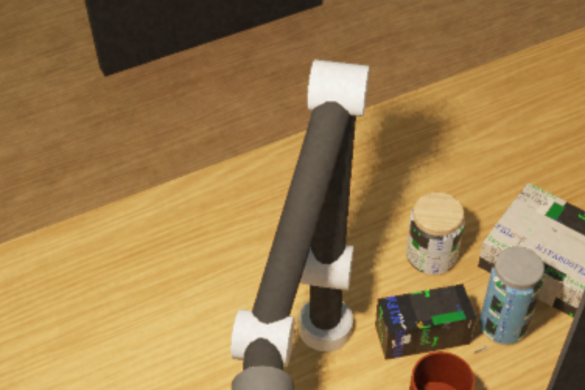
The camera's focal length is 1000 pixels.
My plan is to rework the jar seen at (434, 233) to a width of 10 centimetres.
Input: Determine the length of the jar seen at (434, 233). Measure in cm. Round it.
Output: 12 centimetres
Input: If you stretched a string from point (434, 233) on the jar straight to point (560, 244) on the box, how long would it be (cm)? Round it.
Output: 20 centimetres
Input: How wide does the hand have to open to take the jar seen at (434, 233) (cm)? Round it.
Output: 8 centimetres
